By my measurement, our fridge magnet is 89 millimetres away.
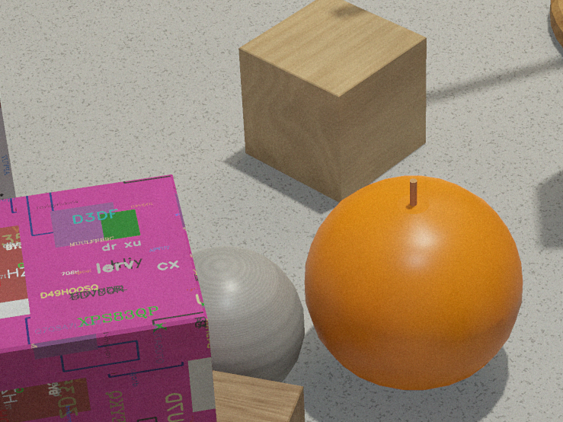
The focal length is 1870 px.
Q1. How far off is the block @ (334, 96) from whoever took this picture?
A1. 732 millimetres

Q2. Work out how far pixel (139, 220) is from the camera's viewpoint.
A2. 520 millimetres

